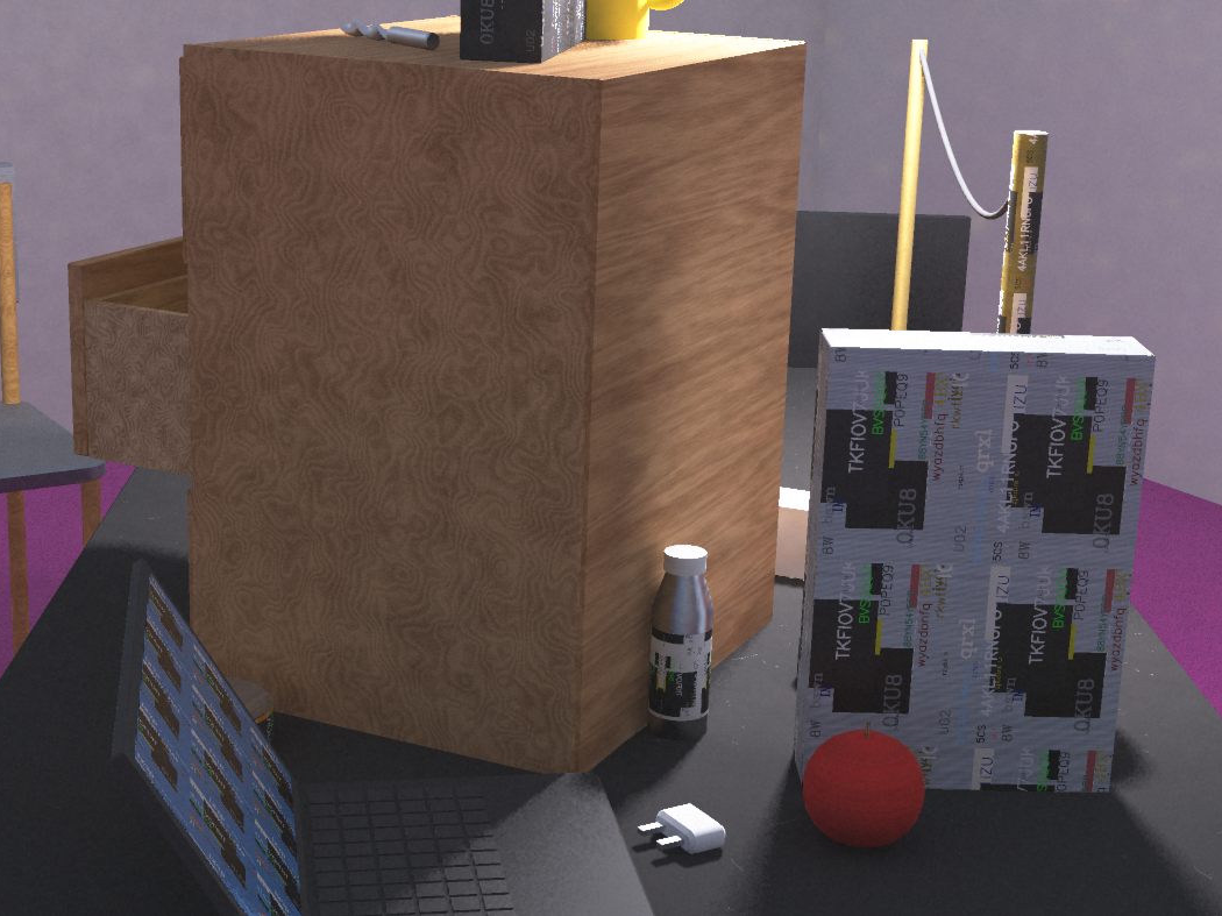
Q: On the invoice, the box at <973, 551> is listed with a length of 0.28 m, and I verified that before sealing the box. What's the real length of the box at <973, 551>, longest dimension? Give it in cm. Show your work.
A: Physical size = 28.0 cm, as given
There's nothing to calculate: the length is 28.0 cm.
